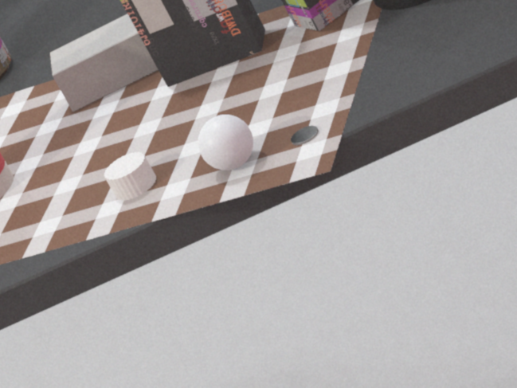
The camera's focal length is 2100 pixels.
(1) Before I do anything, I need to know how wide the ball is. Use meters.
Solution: I'd estimate 0.04 m.
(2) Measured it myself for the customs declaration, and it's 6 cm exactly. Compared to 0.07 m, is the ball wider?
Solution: No
